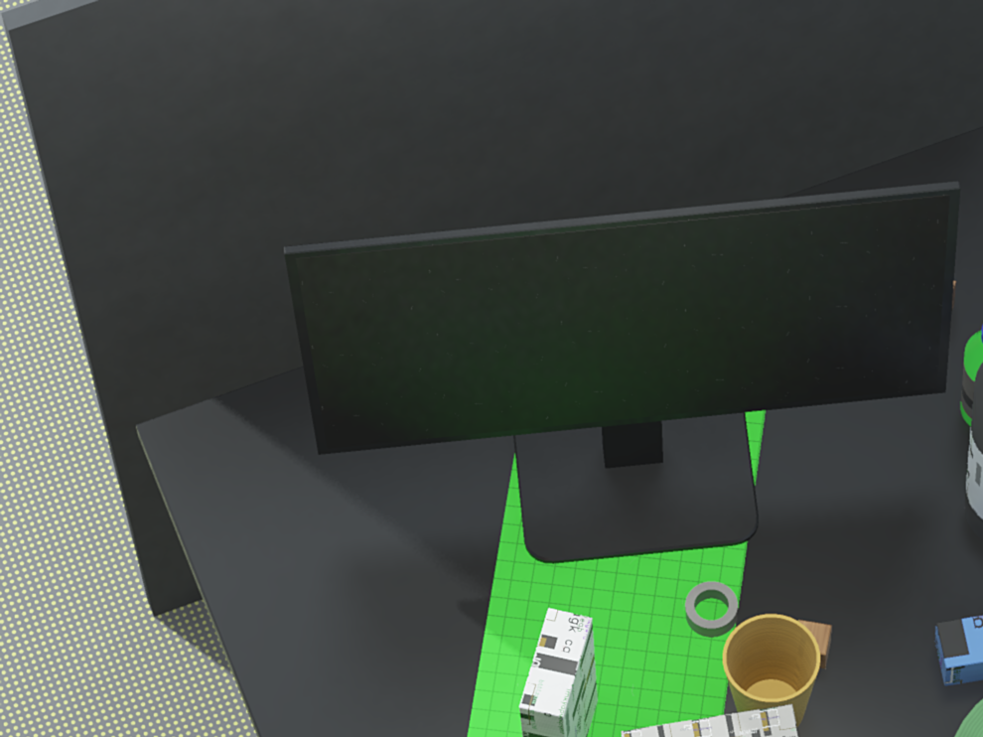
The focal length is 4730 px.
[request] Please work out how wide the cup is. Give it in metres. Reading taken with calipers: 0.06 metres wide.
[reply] 0.06 metres.
